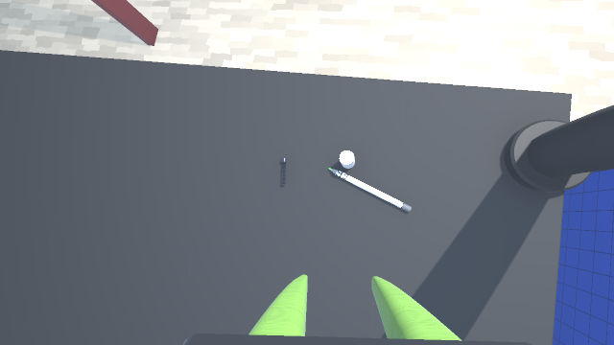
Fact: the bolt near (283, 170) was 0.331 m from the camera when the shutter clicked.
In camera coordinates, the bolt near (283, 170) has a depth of 0.331 m.
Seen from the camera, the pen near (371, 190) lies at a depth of 0.306 m.
